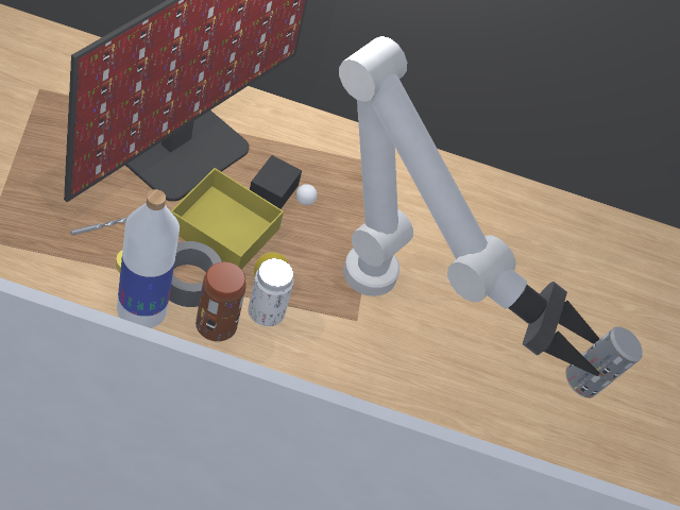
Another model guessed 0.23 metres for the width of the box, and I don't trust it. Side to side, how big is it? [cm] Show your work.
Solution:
Depth ≈ 278.0 cm
Opposite edges: (259, 170), (293, 191)
Size in the image = √((293 - 259)² + (191 - 170)²) = 40 px
Focal length ≈ 1490 px
Physical size = depth · size in the image / focal length = 278.0 · 40 / 1490 = 7.5 cm
